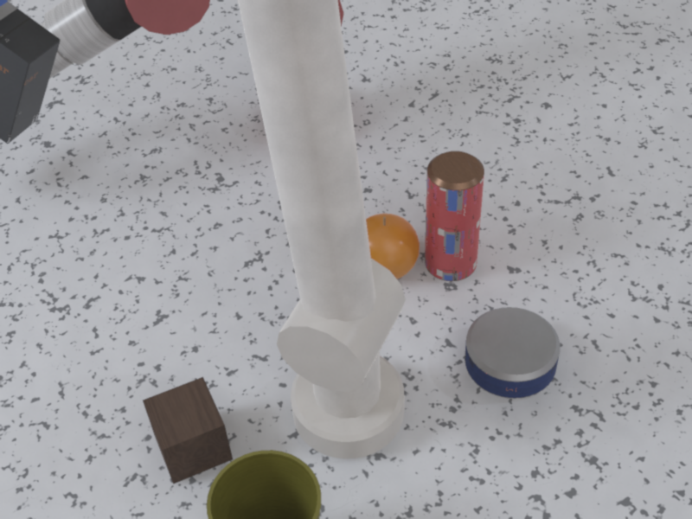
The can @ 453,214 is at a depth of 36 in.
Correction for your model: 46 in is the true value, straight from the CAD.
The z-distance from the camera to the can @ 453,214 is 46 in.
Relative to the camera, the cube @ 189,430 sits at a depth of 41 in.
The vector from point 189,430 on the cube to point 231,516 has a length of 5 in.
